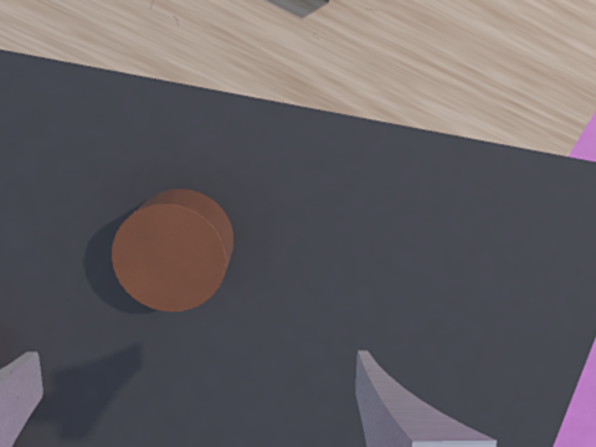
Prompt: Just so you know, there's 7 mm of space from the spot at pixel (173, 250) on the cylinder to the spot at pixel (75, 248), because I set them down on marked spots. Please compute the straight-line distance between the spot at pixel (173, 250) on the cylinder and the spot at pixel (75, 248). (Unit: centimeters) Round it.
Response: Roughly 7 cm. The 7 mm figure must have the wrong number or unit.

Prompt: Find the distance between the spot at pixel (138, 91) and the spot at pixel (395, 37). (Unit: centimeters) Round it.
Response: 13 cm

